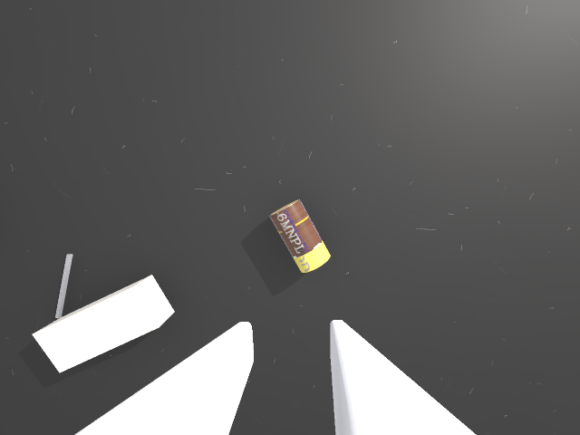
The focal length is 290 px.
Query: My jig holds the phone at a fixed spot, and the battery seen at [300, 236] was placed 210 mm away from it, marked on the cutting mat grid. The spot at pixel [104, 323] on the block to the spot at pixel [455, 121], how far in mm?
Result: 313
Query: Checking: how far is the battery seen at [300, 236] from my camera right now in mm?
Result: 210
